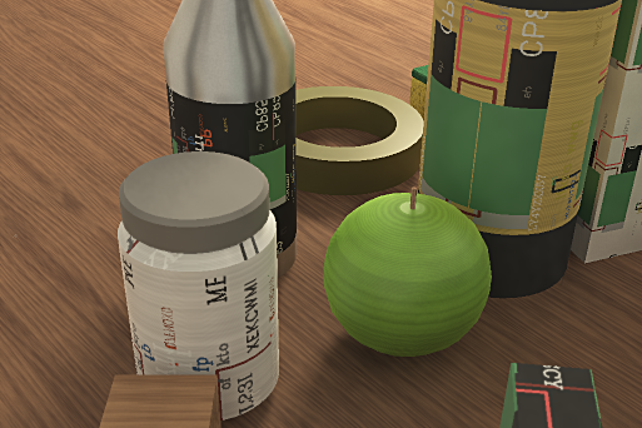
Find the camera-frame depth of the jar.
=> 12.7 in
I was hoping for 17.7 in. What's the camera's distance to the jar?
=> 12.7 in
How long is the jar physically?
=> 3.5 in
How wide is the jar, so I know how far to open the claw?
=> 2.3 in
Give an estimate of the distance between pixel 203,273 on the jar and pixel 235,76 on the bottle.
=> 4.3 in
